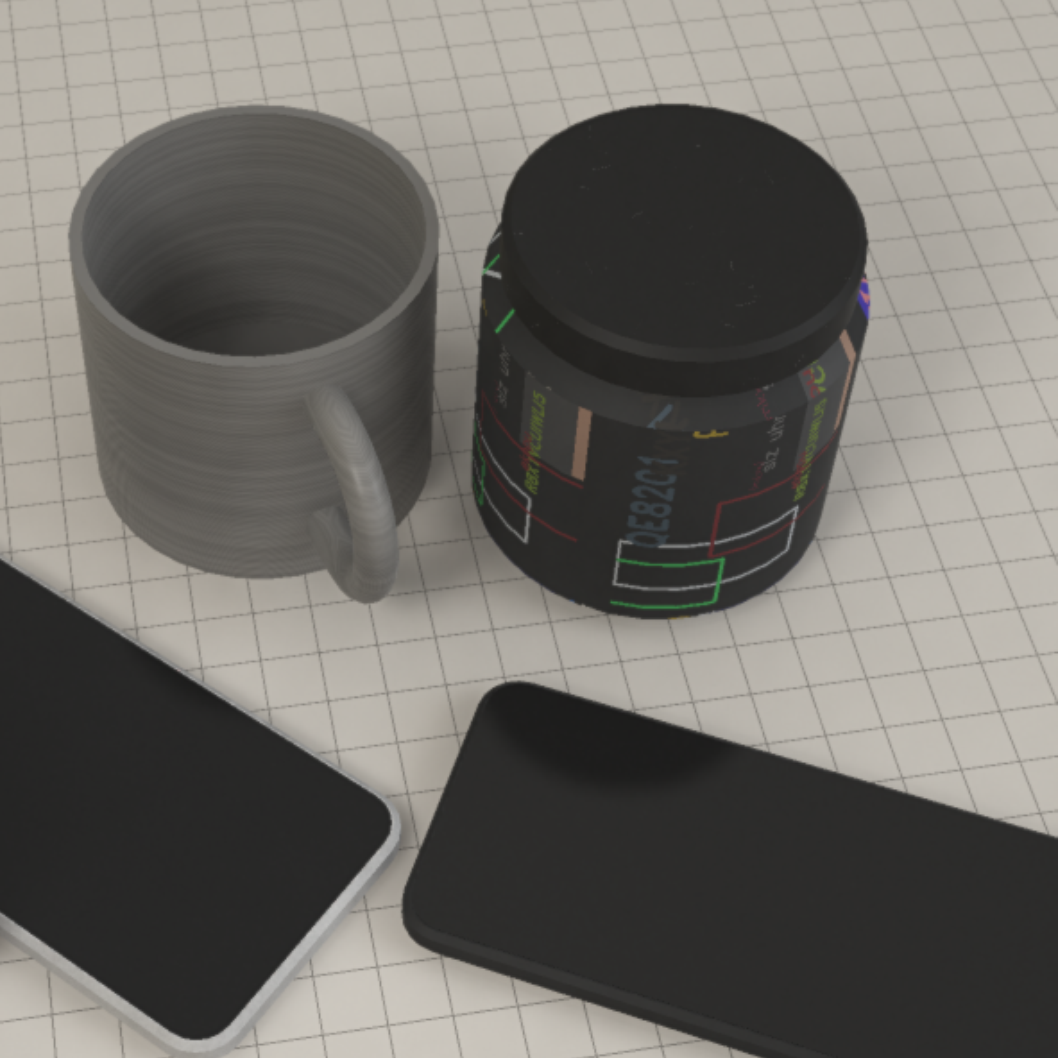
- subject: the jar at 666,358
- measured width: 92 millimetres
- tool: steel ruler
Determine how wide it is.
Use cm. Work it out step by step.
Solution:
Physical span ≈ 9.2 cm (from the question)
Answer: 9.2 cm
